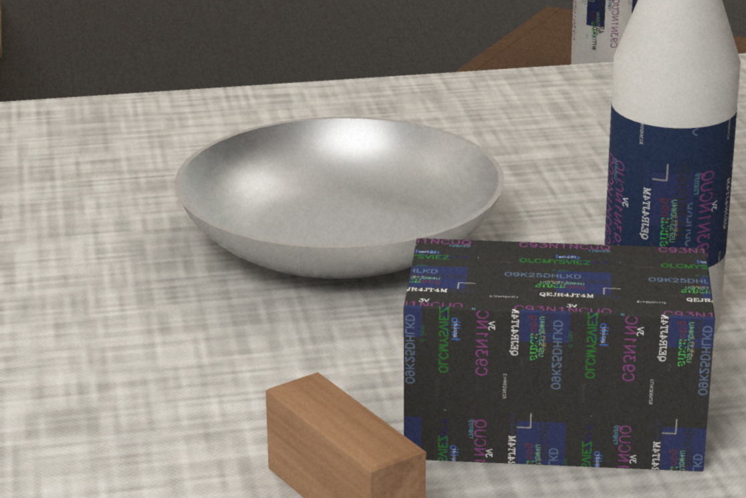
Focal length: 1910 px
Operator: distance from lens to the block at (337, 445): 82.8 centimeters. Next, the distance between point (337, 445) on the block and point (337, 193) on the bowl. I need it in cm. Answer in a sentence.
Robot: A straight line from point (337, 445) on the block to point (337, 193) on the bowl would be 35.2 centimeters long.
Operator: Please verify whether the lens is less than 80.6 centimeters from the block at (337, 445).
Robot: No
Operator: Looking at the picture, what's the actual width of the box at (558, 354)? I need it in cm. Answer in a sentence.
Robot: The width across the box at (558, 354) works out to 14 centimeters.
